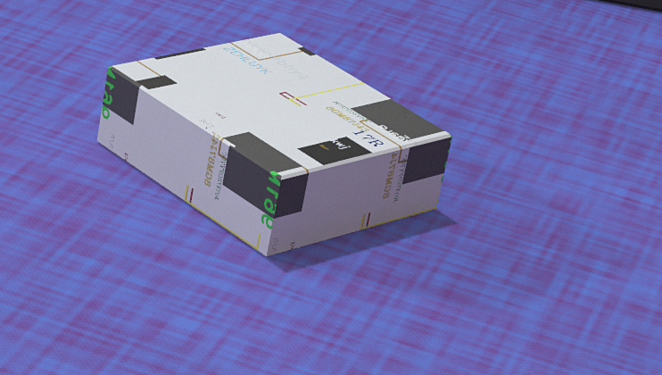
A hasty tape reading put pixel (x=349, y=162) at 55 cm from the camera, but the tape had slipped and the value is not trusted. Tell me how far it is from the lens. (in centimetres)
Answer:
About 72.7 cm.
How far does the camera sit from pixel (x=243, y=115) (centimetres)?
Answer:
About 74.1 cm.
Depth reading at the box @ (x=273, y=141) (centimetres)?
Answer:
About 72.9 cm.
